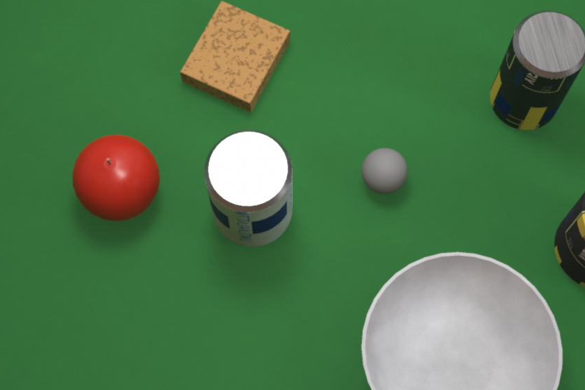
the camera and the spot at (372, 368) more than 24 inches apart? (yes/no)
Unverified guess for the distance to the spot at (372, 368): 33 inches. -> Yes
